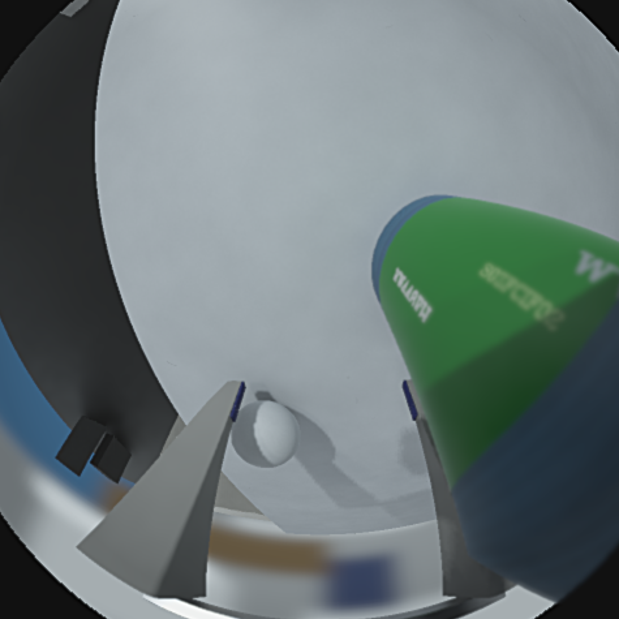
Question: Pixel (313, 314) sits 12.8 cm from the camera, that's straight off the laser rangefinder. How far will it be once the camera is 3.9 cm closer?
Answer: 8.9 cm

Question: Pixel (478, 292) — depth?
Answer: Roughly 3.8 cm

